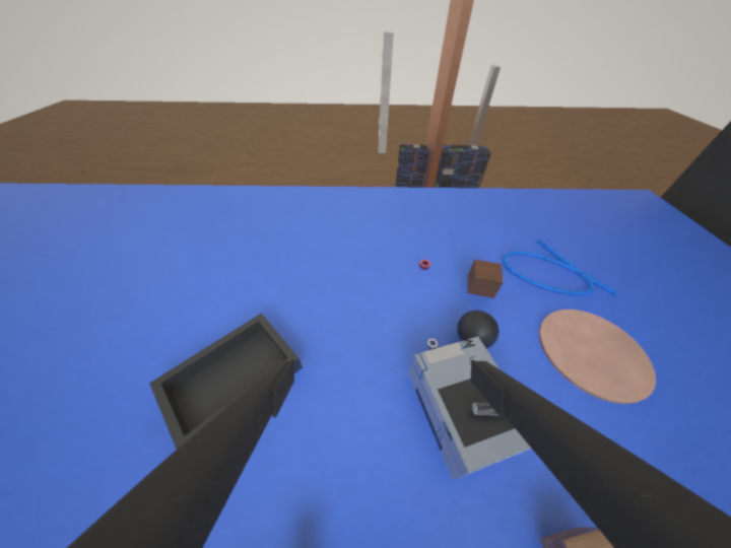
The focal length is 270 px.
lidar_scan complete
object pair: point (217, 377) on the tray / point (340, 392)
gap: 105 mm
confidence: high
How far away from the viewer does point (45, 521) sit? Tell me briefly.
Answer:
166 mm from the camera.
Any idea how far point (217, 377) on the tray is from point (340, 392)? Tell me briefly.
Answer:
Straight line: 105 mm.
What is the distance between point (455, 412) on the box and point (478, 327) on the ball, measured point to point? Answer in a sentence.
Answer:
I get 78 mm.
